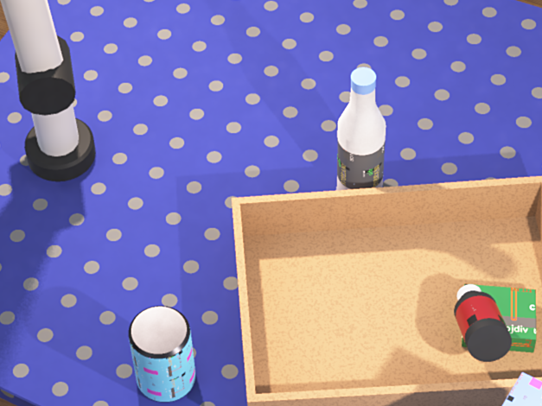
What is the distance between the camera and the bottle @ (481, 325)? 175 cm
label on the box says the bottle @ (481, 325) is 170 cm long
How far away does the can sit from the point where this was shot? 178 cm
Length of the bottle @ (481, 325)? 170 cm can't be right. It looks like about 10 cm.
